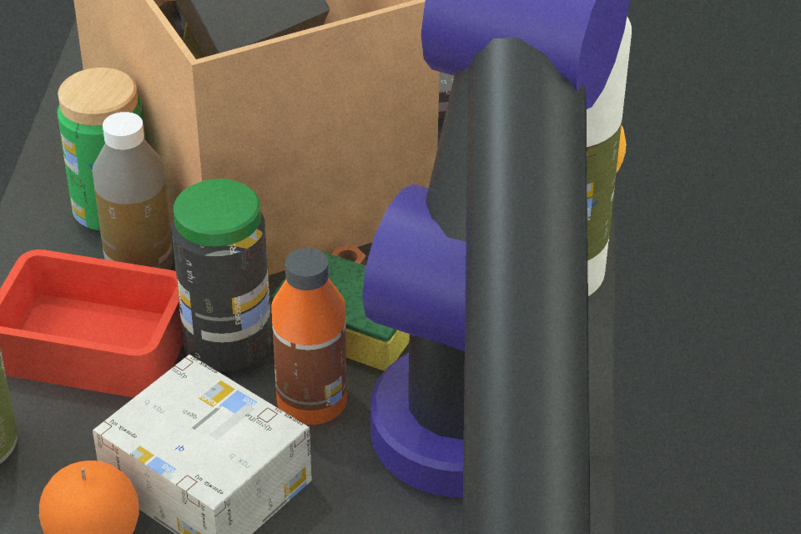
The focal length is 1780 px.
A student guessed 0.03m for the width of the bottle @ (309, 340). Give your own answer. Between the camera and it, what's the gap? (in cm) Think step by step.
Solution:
Physical span ~ 5.1 cm
Opposite edges: (273, 337), (345, 335)
Span in the image = sqrt((345 - 273)**2 + (337 - 335)**2) = 72 px
Depth = focal length * physical span / span in the image = 1780 * 5.1 / 72 = 126.1 cm
